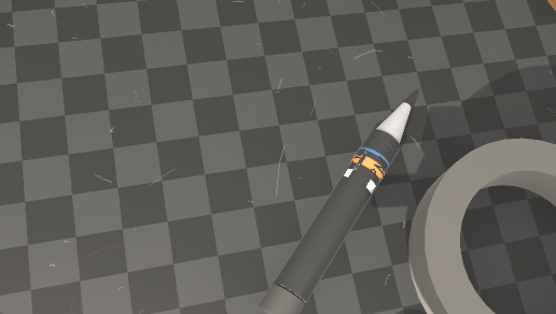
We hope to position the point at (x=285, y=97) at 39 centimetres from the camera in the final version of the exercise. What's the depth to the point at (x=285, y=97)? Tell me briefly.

The point at (x=285, y=97) sits 28 centimetres from the camera.

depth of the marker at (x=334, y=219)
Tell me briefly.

The marker at (x=334, y=219) sits 24 centimetres from the camera.

